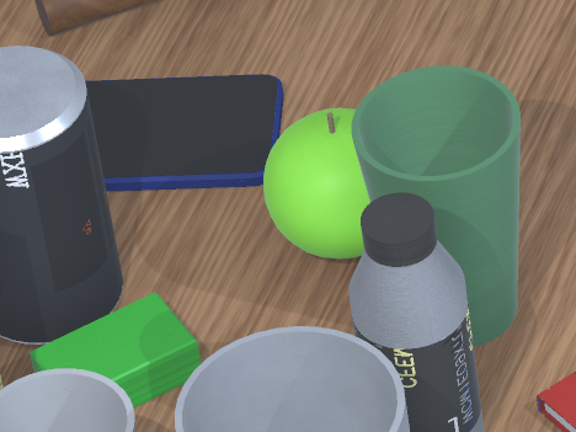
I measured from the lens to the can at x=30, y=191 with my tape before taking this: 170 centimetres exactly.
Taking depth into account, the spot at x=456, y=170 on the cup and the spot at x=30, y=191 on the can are 14 centimetres apart.
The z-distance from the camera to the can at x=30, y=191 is 170 centimetres.
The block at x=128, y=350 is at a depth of 172 centimetres.
